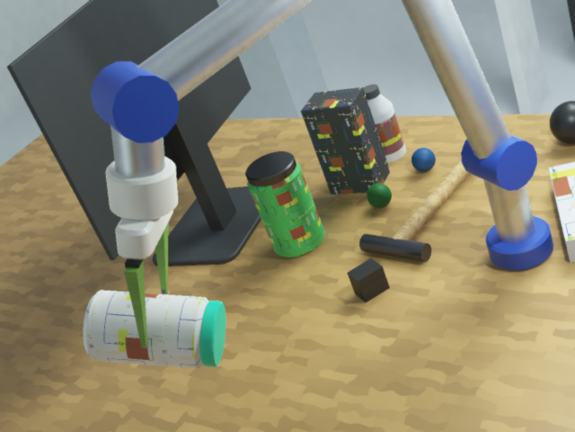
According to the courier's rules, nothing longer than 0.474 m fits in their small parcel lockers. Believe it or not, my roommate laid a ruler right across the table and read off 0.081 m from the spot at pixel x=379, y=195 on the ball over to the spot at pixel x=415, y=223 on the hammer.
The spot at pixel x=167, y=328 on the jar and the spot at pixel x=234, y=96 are 0.588 m apart.
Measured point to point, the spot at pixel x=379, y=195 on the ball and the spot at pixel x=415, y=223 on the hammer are 0.081 m apart.
